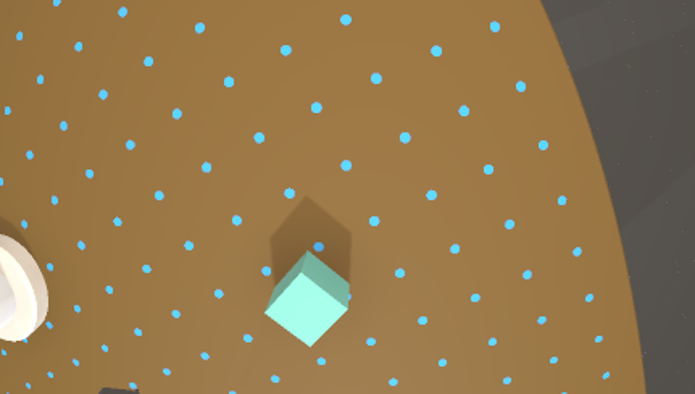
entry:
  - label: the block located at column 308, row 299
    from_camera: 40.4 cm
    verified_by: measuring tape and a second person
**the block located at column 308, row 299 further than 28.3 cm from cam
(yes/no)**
yes

